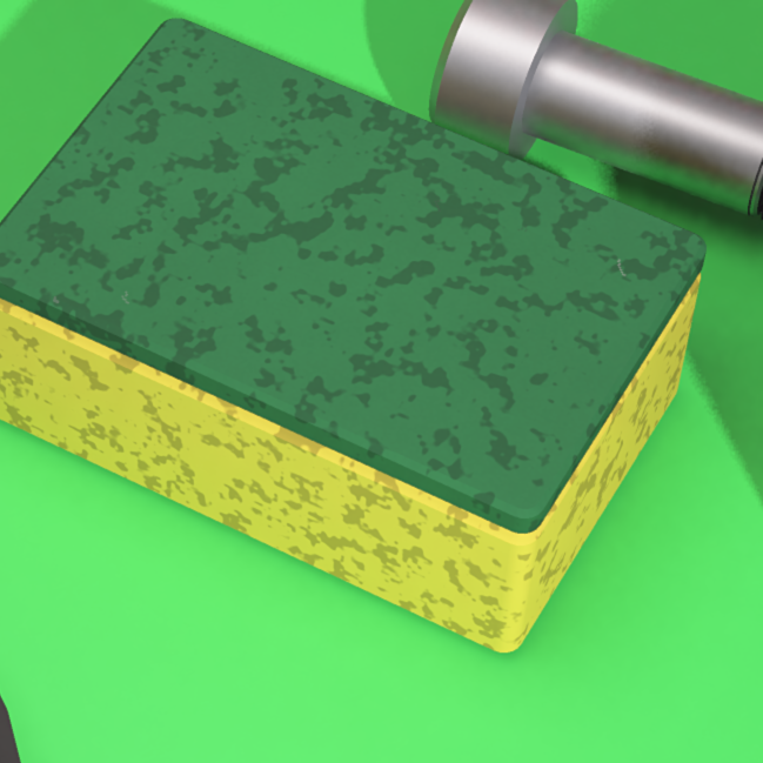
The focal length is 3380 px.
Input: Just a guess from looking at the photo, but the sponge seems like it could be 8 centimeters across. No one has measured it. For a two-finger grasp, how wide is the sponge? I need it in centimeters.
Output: about 7.5 cm
